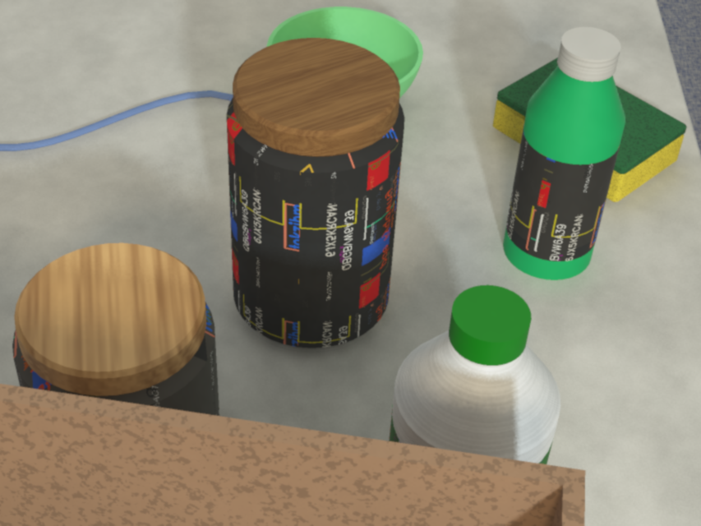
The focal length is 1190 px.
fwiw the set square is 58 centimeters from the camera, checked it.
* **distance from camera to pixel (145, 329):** 50.6 centimeters.
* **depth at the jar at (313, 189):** 55.1 centimeters.
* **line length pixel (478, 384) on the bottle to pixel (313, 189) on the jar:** 14.5 centimeters.
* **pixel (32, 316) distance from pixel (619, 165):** 37.1 centimeters.
